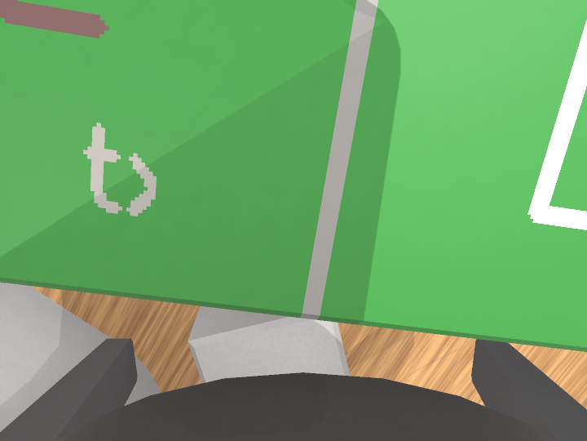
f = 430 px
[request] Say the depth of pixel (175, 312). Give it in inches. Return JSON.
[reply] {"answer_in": 5.3}
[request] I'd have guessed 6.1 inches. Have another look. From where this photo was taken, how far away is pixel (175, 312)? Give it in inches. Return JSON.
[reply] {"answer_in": 5.3}
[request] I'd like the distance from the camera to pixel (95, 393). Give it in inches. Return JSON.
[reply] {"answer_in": 3.4}
